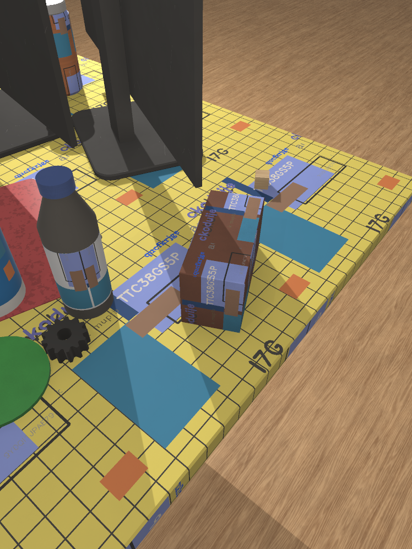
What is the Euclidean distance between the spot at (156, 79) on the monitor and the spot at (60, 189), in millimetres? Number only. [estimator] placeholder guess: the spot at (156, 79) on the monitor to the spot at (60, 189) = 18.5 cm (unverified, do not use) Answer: 225
